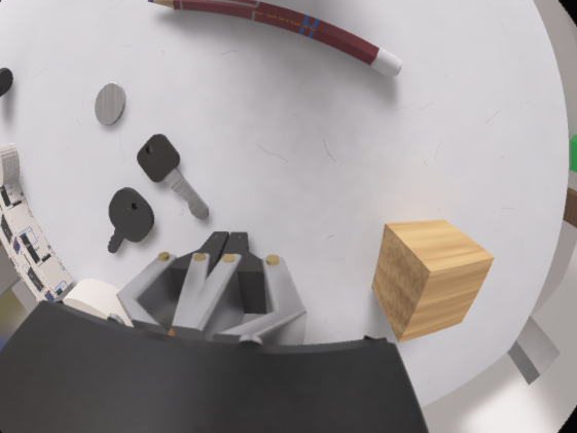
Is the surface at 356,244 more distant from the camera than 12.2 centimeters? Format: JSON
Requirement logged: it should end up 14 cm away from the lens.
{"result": false}
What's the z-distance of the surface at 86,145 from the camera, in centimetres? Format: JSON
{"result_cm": 7.6}
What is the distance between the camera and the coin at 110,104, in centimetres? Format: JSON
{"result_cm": 6.9}
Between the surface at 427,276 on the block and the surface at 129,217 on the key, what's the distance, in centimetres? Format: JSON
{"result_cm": 13.3}
